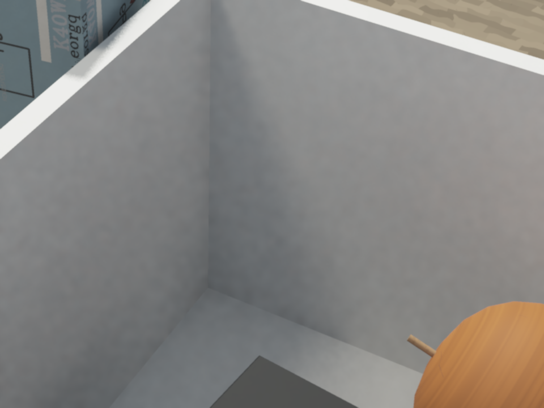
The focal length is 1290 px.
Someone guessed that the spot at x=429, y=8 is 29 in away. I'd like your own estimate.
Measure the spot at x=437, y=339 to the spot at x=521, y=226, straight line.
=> 3 in
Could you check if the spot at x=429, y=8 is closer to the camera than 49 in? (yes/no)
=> no
